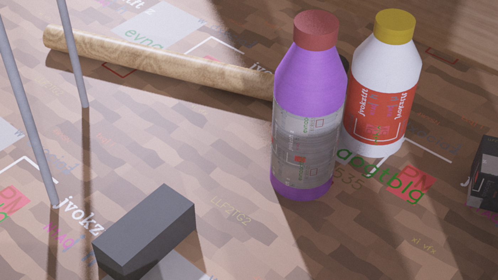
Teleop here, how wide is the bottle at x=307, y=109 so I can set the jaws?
5 cm

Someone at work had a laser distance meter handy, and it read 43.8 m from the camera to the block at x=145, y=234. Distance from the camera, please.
That 43.8 m doesn't fit this picture. I'd estimate 43.8 cm.

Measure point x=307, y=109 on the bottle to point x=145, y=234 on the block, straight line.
14.4 cm

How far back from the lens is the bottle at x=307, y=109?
43 cm

